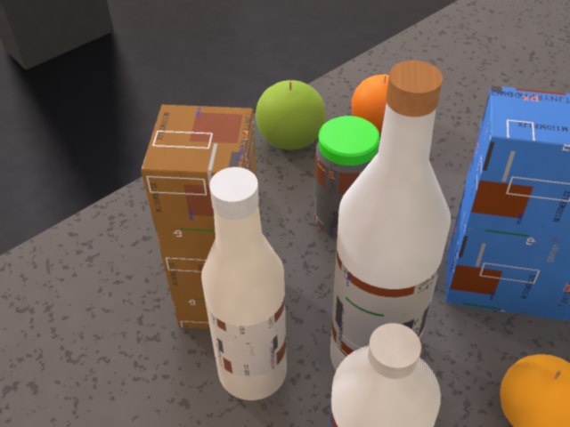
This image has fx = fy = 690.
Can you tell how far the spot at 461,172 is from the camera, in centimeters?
Around 75.9 cm
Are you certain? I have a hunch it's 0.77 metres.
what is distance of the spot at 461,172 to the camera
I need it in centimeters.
Around 75.9 cm
